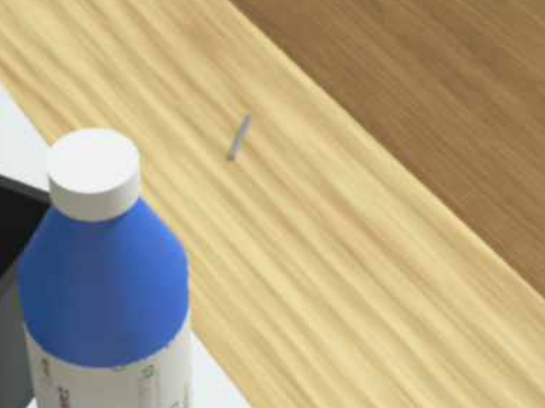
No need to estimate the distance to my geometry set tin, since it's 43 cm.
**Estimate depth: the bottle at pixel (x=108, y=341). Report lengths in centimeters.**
Around 50.7 cm.

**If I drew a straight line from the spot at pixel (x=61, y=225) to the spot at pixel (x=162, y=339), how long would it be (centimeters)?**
Just about 5.6 cm.

